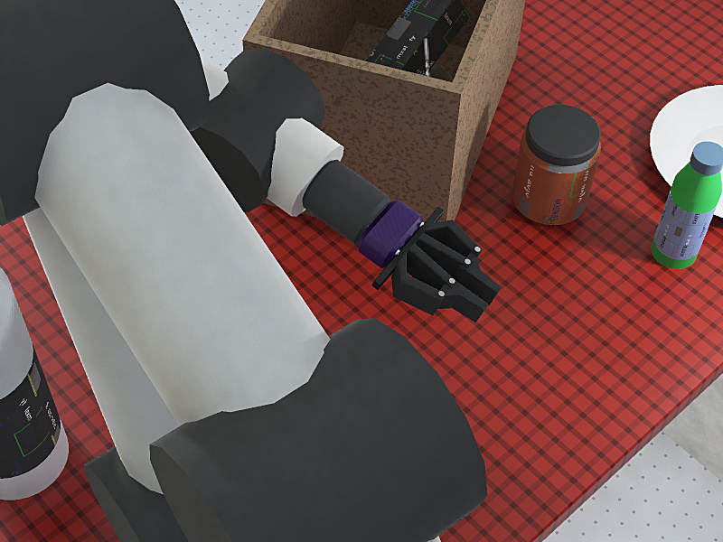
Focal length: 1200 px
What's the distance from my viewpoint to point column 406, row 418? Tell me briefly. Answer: Close to 53.3 centimetres.
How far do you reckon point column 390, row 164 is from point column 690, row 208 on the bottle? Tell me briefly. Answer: Just about 28.1 centimetres.
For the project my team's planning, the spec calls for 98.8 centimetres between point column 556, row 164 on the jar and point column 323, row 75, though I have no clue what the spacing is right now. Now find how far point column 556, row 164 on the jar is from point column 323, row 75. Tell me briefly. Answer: About 24.7 centimetres, straight-line.
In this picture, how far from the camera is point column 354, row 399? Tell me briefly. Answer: 53.4 centimetres.
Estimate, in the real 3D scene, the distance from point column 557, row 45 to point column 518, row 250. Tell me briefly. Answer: 30.6 centimetres or so.
